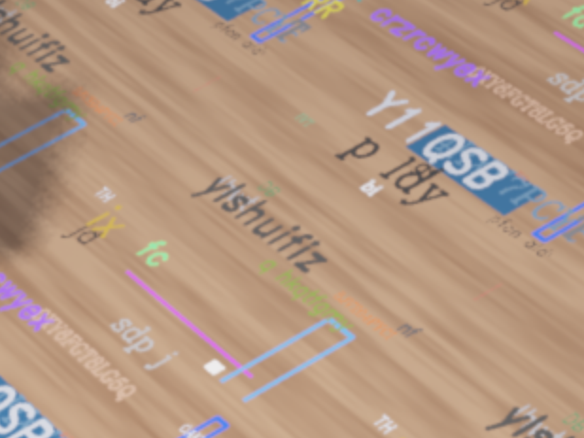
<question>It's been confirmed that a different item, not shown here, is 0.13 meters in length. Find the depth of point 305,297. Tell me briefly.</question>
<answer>Point 305,297 sits about 1.25 meters away.</answer>
